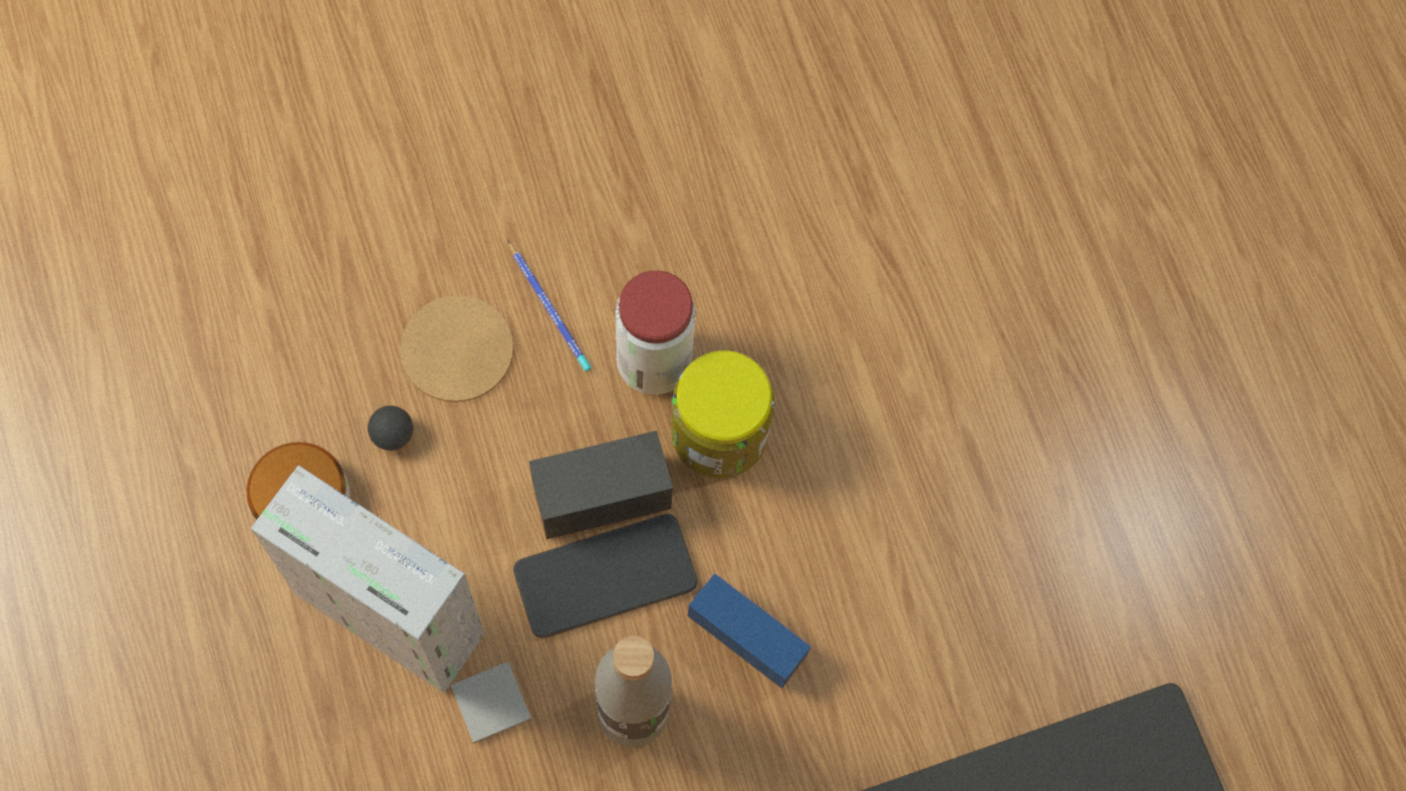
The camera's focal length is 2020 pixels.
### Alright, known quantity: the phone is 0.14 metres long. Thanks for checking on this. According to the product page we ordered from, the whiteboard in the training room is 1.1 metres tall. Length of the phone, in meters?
0.14 metres

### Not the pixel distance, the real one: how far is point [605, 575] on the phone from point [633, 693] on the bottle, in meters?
0.2 metres

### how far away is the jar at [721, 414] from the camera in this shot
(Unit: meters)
1.59 metres

